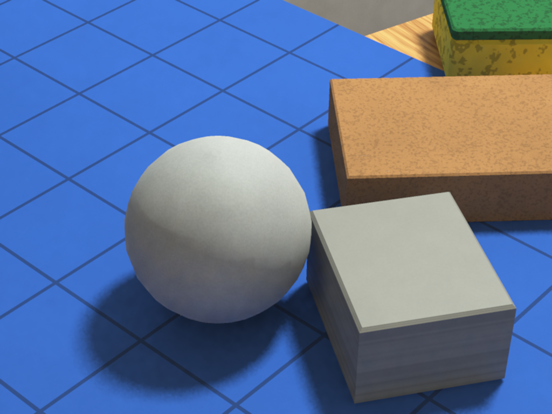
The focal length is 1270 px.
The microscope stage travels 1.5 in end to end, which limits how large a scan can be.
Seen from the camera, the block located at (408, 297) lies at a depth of 16.7 in.
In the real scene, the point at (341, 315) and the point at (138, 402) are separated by 3 in, point to point.
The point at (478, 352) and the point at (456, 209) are 2.3 in apart.
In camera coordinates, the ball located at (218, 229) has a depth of 16.6 in.
